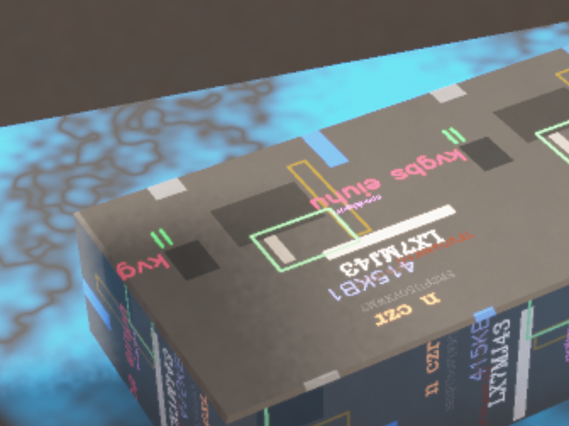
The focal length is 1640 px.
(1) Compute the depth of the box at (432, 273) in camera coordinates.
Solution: 12.1 in
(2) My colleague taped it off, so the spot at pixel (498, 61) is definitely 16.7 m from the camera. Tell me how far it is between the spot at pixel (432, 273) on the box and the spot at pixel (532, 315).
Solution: 0.8 in
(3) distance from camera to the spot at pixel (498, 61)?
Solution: It looks closer to 16.7 in, so I'd double-check that 16.7 m.
